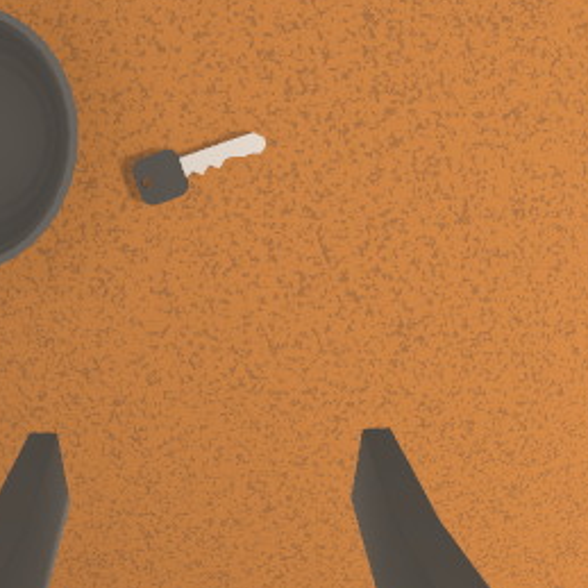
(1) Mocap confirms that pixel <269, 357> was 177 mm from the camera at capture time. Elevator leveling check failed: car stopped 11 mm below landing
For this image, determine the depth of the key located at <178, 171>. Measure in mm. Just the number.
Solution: 158
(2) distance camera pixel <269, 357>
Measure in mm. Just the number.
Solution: 177
